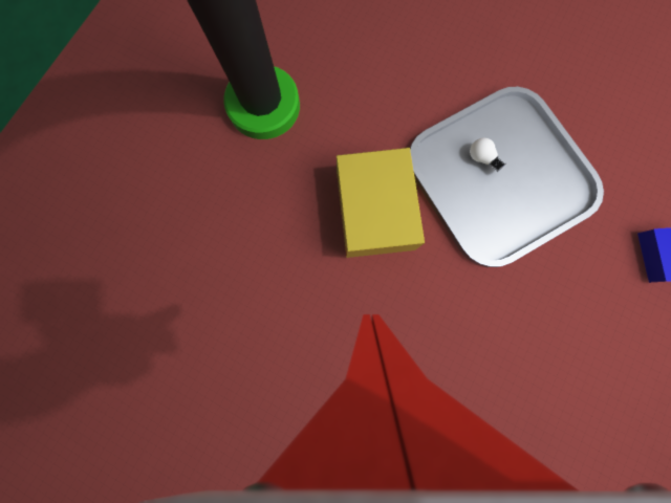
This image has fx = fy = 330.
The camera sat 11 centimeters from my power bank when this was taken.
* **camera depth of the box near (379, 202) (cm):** 35
